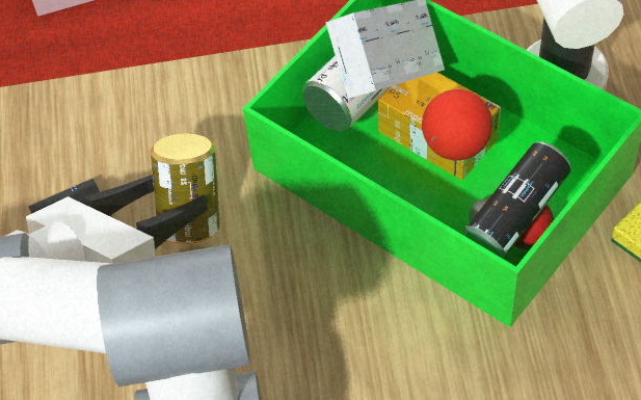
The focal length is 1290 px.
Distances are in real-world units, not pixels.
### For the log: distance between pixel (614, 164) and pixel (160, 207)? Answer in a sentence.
My estimate is 0.52 meters.

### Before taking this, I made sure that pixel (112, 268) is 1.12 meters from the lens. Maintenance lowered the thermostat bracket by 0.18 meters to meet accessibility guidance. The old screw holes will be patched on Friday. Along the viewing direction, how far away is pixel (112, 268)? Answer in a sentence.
The depth is 1.12 meters.

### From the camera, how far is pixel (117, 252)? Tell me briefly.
1.35 meters from the camera.

